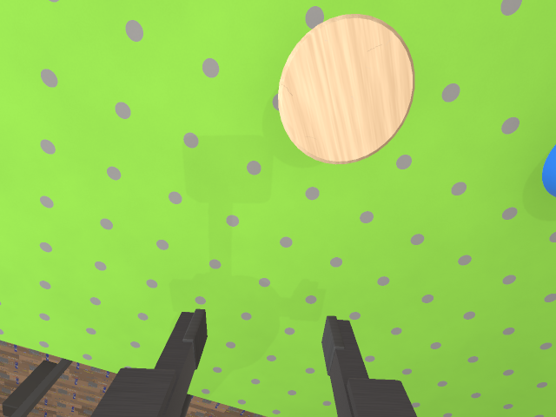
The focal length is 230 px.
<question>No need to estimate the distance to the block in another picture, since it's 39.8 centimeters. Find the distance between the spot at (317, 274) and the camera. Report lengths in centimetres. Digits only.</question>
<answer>17.5</answer>
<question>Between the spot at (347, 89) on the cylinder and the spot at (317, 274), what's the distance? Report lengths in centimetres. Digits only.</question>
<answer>13.3</answer>
